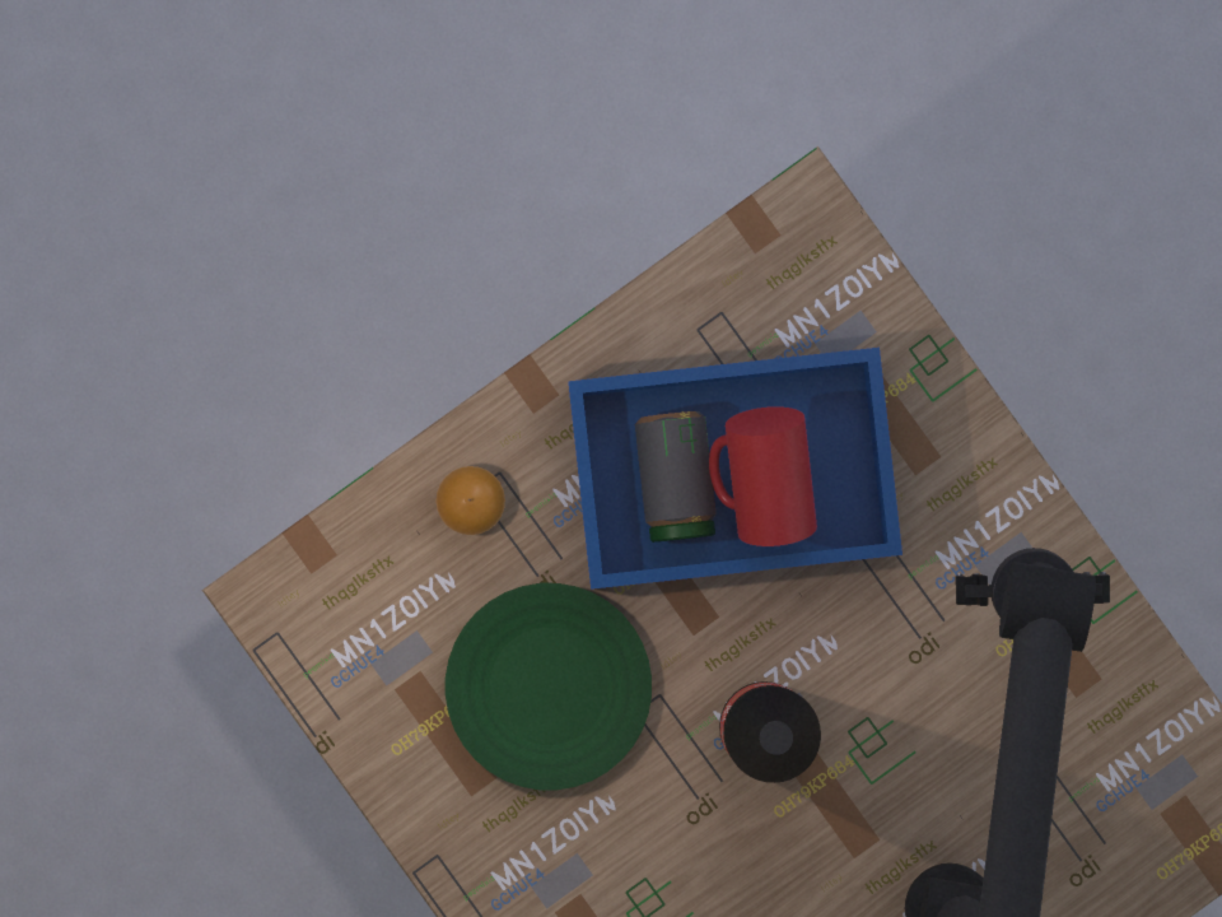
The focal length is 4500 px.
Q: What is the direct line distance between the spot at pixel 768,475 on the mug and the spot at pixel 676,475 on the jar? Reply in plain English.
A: Straight-line distance, the spot at pixel 768,475 on the mug to the spot at pixel 676,475 on the jar: 0.11 m.
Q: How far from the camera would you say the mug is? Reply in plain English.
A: The z-distance from the camera to the mug is 4.24 m.
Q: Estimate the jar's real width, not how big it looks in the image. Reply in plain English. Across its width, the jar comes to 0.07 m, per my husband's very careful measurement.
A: In reality, the jar is 0.07 m wide.
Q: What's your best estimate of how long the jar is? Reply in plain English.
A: The overall length of the jar works out to 0.13 m.
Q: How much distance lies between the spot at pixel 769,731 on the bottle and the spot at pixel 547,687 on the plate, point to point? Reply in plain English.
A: A straight line from the spot at pixel 769,731 on the bottle to the spot at pixel 547,687 on the plate would be 0.39 m long.
